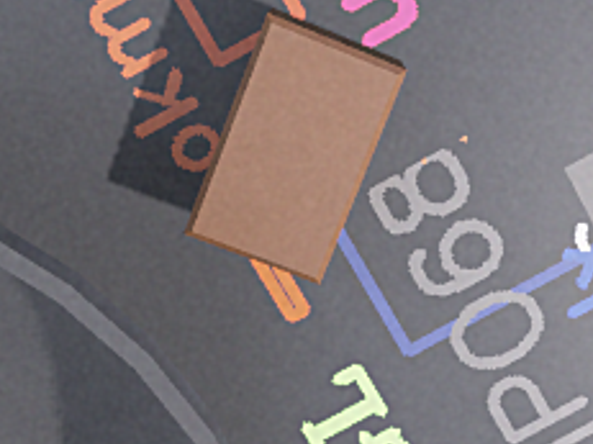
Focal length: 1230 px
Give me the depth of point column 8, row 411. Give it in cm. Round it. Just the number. 24
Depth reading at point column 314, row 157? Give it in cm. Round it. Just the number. 21
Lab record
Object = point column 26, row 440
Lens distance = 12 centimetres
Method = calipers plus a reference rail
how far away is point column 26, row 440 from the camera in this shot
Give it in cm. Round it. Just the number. 12
